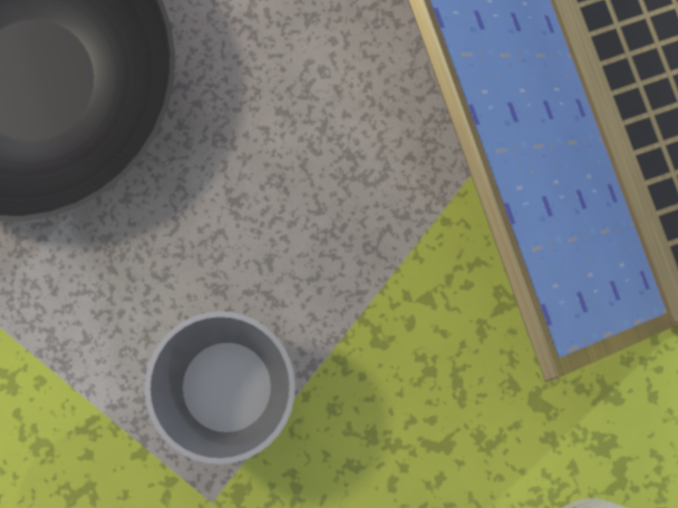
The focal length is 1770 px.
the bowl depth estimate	42.1 inches
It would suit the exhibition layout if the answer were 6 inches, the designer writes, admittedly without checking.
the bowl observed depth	42.1 inches
